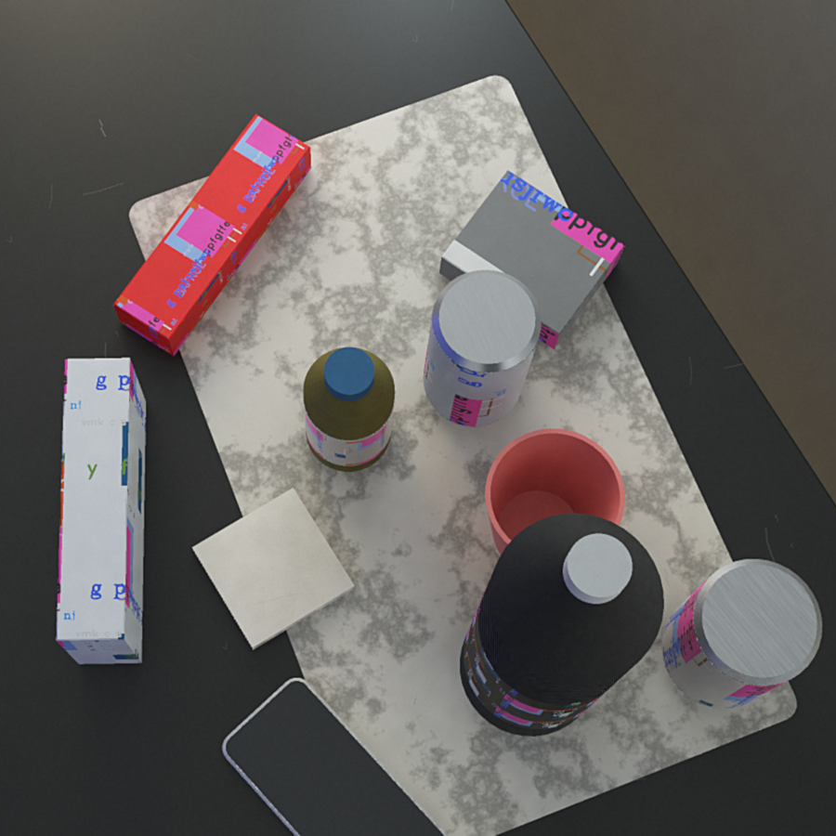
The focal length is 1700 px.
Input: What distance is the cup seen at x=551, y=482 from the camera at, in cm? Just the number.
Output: 109.7
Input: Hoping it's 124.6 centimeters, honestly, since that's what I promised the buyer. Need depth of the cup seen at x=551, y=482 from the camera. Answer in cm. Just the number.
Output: 109.7
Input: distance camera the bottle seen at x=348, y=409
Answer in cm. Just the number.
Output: 102.5
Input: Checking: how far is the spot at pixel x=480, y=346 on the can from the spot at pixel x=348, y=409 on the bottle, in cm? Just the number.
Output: 8.8
